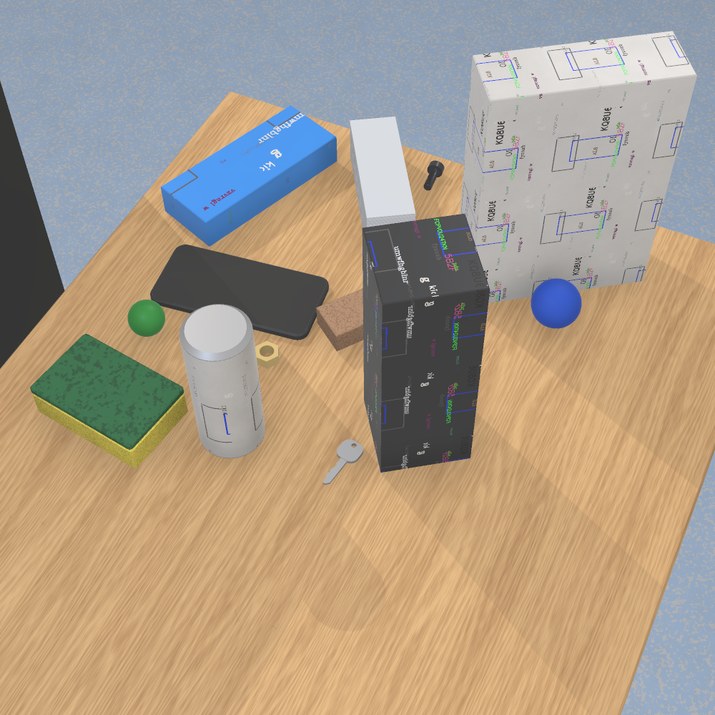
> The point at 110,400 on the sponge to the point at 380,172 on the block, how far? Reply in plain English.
Around 12.8 inches, point to point.
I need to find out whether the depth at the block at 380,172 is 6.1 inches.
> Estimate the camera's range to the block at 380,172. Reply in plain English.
42.9 inches.
